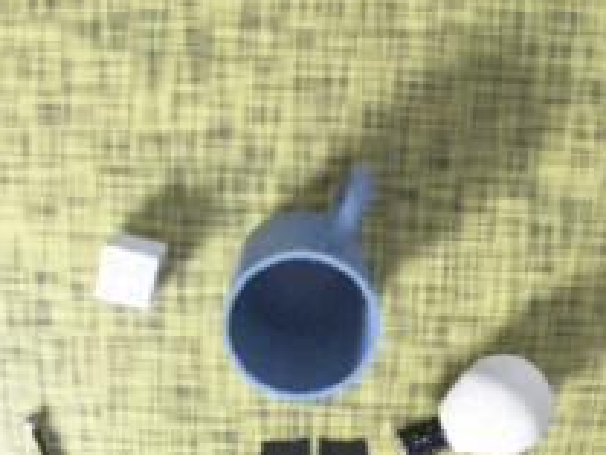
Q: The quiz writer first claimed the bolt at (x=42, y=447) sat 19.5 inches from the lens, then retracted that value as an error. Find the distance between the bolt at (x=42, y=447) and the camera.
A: approximately 18.7 inches
